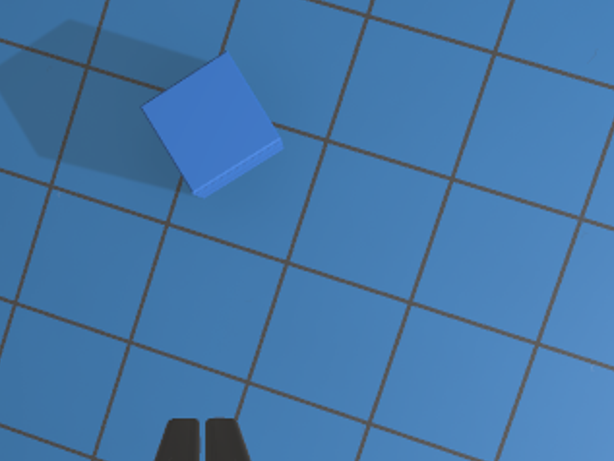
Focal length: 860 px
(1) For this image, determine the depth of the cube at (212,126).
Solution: Close to 34 cm.
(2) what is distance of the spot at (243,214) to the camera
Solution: Maybe 38.1 cm.
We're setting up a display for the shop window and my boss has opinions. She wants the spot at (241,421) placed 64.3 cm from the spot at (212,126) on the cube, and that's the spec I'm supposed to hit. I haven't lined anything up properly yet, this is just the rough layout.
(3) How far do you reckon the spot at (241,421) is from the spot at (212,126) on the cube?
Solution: Looks like 13.3 cm.
